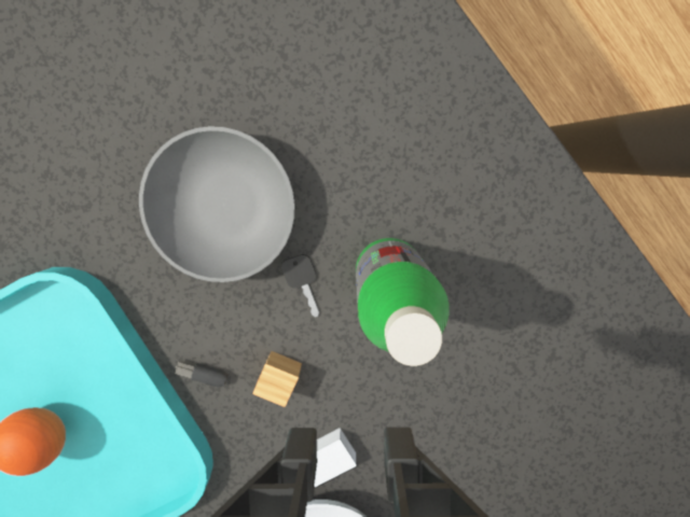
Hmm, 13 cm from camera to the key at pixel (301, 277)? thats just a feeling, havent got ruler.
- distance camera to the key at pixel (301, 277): 43 cm.
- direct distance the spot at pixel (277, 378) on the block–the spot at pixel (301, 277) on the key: 9 cm.
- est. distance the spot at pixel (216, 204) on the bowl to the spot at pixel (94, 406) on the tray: 23 cm.
